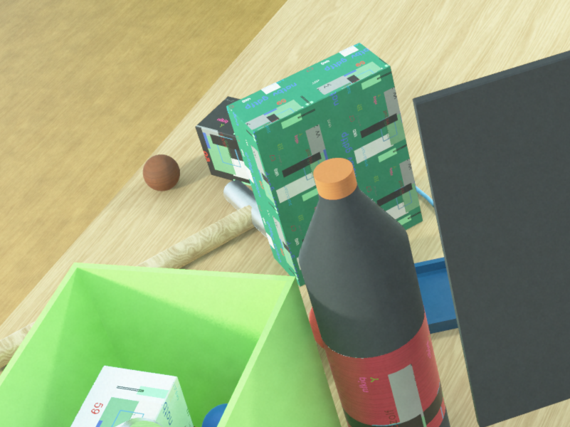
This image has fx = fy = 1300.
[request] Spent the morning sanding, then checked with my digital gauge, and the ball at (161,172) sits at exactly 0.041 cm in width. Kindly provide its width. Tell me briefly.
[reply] It looks closer to 0.041 meters, so I'd double-check that 0.041 cm.
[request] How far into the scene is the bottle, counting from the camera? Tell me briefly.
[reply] The camera is 1.013 meters from the bottle.
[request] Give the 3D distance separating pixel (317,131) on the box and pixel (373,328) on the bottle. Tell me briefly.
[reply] 0.307 meters or so.
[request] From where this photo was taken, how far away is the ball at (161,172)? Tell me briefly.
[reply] Around 1.485 meters.
